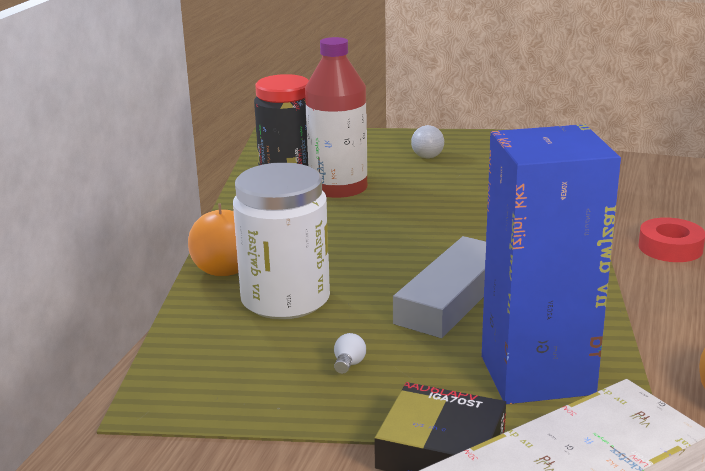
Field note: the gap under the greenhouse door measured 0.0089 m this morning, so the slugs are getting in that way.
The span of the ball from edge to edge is 0.039 m.
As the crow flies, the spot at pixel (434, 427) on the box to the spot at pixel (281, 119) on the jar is 0.515 m.
